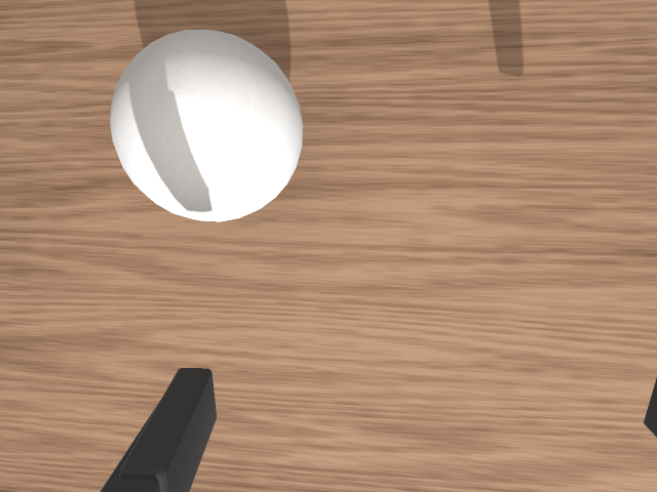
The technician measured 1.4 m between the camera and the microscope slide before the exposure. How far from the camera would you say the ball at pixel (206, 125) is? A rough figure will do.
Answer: 0.11 m
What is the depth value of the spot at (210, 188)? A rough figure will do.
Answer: 0.12 m
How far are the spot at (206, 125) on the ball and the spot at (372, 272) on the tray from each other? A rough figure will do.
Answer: 0.08 m
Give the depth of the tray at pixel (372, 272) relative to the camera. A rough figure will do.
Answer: 0.16 m
